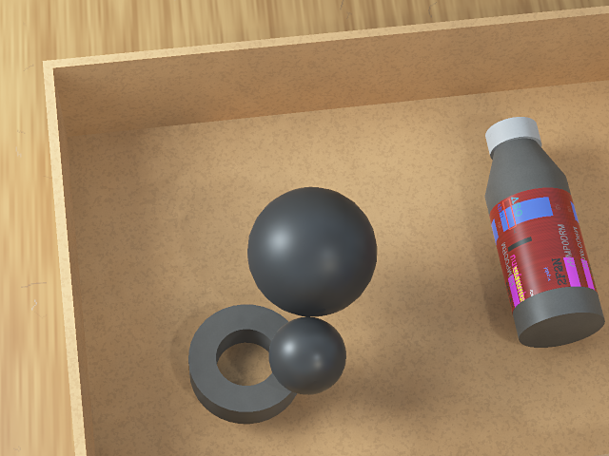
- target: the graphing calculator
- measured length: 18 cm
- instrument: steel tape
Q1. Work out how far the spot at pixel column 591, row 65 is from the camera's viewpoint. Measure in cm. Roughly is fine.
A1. The depth of the spot at pixel column 591, row 65 is 83 cm.

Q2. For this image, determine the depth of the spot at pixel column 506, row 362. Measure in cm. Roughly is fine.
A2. The camera is separated from the spot at pixel column 506, row 362 by 76 cm.

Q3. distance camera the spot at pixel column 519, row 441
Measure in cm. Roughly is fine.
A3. The distance between the lens and the spot at pixel column 519, row 441 is 74 cm.

